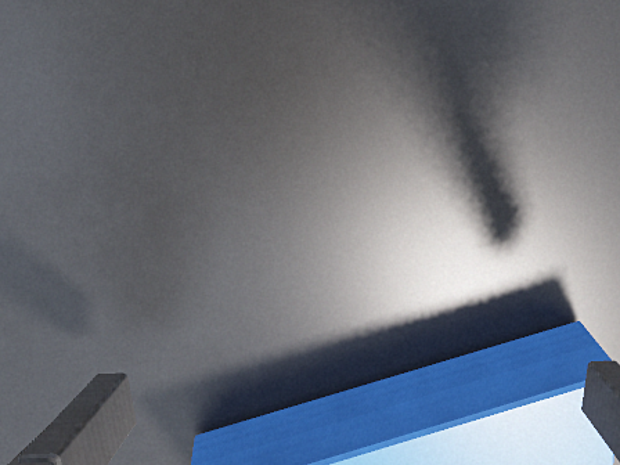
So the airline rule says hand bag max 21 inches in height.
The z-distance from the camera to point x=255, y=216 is 4.9 inches.
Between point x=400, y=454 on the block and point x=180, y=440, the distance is 2.7 inches.
